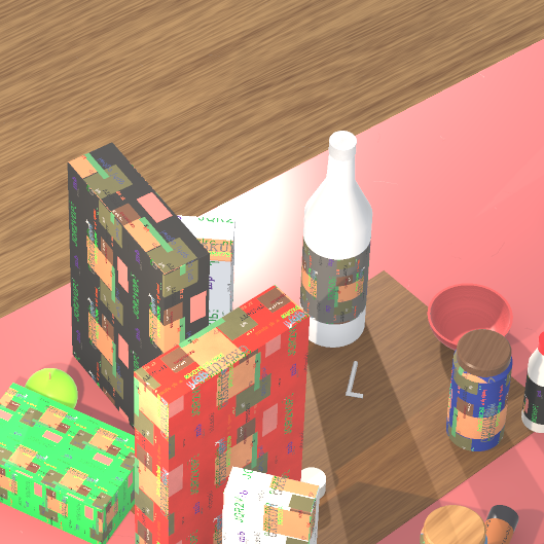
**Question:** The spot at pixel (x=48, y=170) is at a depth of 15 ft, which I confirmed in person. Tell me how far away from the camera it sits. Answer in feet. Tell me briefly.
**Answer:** It's 15 ft, as stated.

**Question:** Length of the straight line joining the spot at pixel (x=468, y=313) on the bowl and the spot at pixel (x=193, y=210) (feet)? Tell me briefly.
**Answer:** It comes to 4 ft.

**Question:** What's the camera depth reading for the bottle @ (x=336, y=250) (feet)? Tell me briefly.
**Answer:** 11 ft from the camera.

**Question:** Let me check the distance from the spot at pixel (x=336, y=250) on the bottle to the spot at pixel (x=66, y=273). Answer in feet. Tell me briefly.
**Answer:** 4 ft

